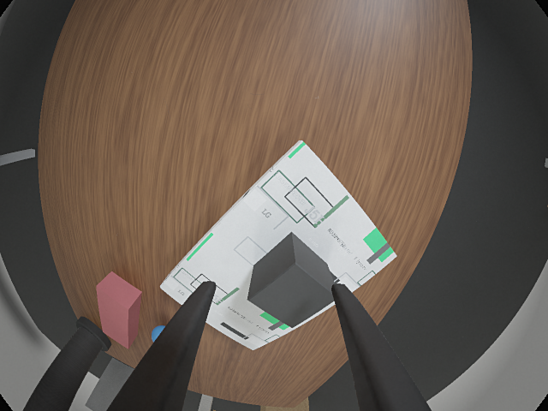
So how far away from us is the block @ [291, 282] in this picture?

The z-distance from the camera to the block @ [291, 282] is 4.5 in.

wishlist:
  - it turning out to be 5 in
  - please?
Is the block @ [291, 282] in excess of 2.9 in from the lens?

Yes

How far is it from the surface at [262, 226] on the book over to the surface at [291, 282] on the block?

Taking depth into account, the surface at [262, 226] on the book and the surface at [291, 282] on the block are 1.9 in apart.

